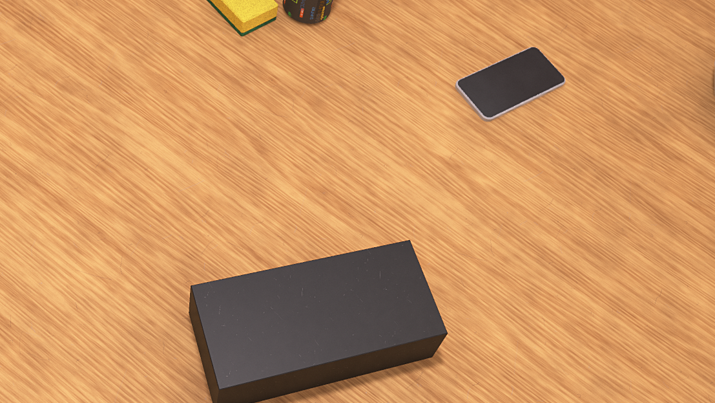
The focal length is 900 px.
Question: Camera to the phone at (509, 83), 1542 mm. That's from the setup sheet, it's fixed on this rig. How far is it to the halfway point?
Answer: 771 mm

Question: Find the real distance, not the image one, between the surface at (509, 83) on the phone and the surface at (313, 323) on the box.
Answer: approx. 614 mm

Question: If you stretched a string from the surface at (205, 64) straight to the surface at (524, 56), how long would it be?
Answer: approx. 552 mm

